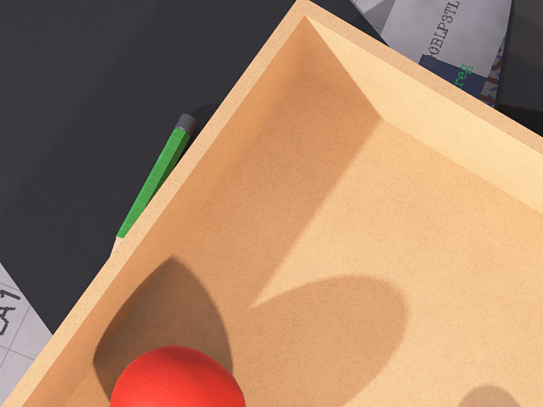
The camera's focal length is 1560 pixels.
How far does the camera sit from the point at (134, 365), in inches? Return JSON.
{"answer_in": 30.6}

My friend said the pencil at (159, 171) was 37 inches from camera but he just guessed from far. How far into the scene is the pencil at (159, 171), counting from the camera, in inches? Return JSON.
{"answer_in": 33.9}

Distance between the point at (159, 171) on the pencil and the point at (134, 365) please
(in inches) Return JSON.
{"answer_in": 5.1}

